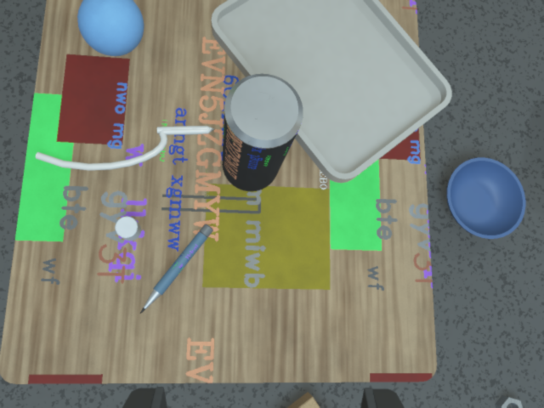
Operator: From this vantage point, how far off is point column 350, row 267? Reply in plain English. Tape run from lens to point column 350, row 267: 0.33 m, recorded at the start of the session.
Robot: The range from the camera to point column 350, row 267 is 0.33 m.
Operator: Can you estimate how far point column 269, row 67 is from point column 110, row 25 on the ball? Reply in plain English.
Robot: The vector from point column 110, row 25 on the ball to point column 269, row 67 has a length of 0.117 m.
